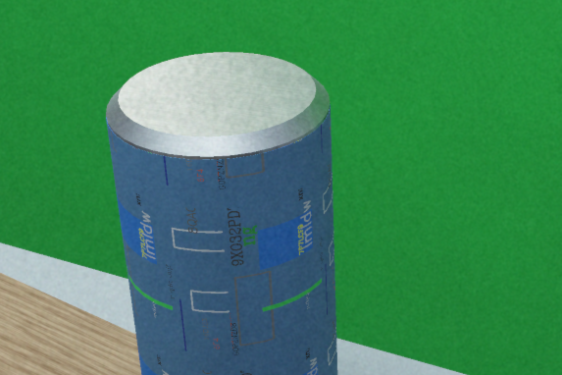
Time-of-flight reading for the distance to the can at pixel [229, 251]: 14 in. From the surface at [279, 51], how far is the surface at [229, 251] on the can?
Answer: 16.8 in
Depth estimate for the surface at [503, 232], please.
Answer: 29.4 in
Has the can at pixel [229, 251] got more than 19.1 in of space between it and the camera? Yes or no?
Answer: no
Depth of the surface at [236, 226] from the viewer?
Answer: 13.8 in
